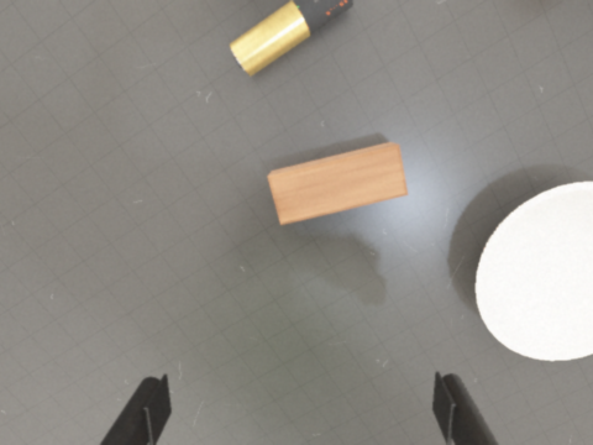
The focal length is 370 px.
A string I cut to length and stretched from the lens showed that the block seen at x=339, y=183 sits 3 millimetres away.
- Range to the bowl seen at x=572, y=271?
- Roughly 176 millimetres
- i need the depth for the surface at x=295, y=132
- Roughly 168 millimetres
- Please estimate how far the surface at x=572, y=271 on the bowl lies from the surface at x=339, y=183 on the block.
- Roughly 127 millimetres
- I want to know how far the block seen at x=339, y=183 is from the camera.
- I think there's been a mix-up: it looks like 154 millimetres, not 3 millimetres.
